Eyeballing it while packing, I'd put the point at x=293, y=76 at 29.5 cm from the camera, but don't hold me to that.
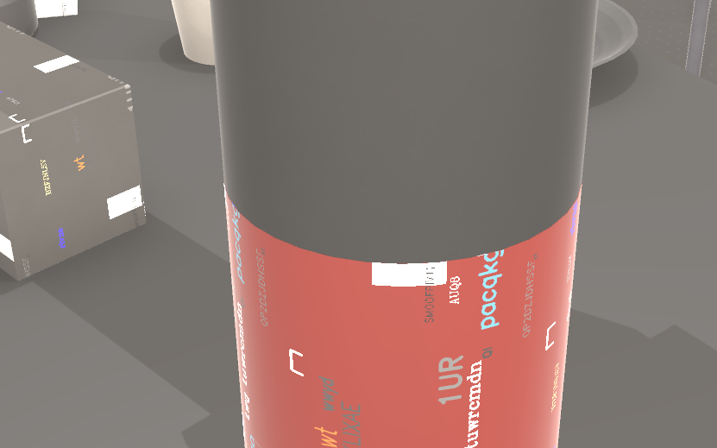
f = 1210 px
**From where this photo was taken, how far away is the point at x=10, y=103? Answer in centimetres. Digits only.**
52.6

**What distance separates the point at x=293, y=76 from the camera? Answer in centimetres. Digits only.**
24.7

